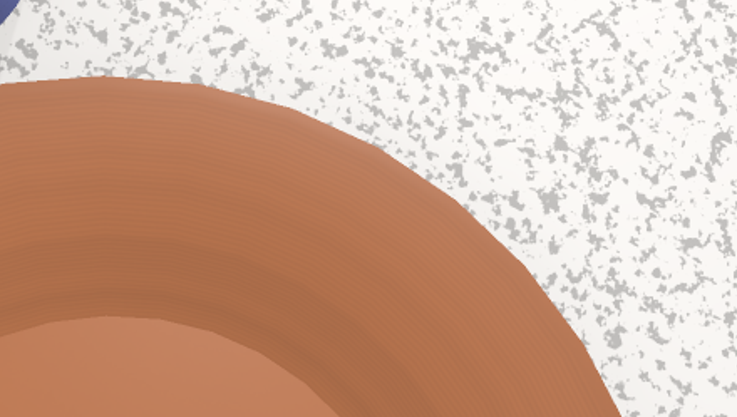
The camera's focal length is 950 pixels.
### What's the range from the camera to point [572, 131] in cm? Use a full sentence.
The camera is separated from point [572, 131] by 23 cm.

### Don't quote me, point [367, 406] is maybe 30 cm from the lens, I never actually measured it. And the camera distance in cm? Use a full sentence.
The z-distance from the camera to point [367, 406] is 20 cm.

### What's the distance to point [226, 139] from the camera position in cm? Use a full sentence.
Relative to the camera, point [226, 139] sits at a depth of 19 cm.

